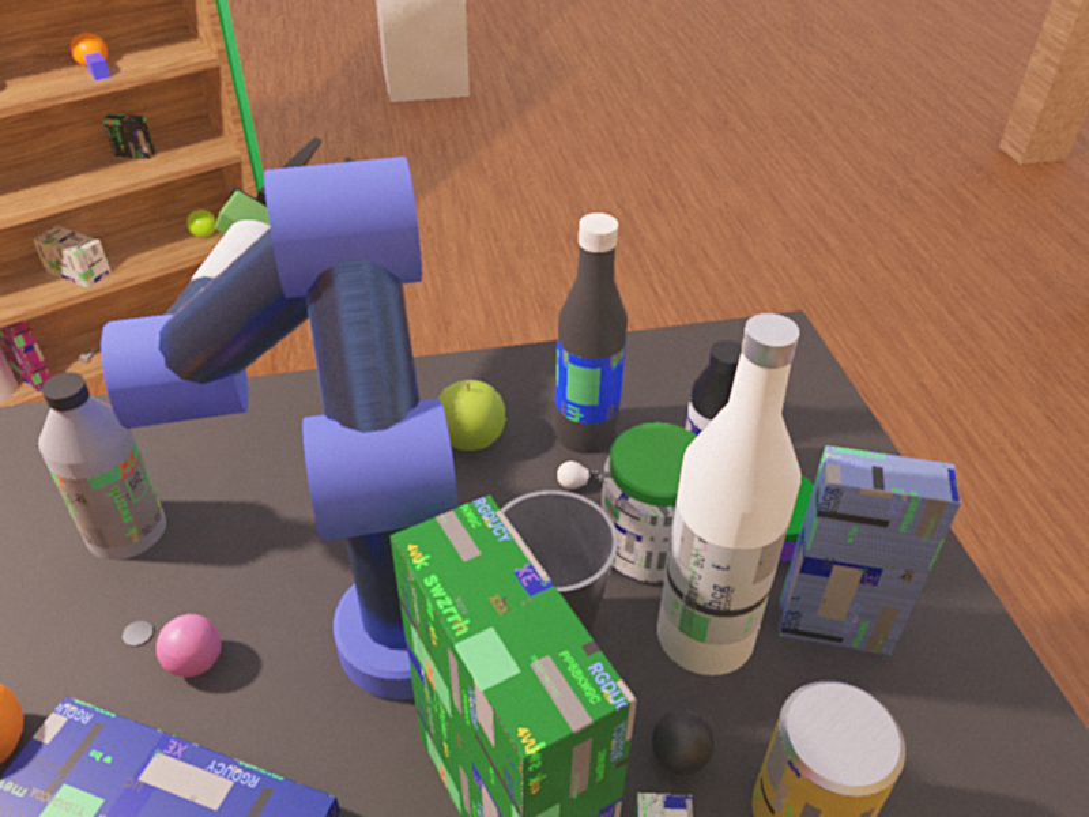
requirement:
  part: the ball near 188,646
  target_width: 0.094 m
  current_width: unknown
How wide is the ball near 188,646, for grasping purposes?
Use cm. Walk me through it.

Depth ≈ 69.3 cm
Opposite edges: (157, 645), (219, 645)
Size in the image = 219 − 157 = 62 px
Focal length ≈ 950 px
Physical size = depth × size in the image / focal length = 69.3 × 62 / 950 = 4.5 cm
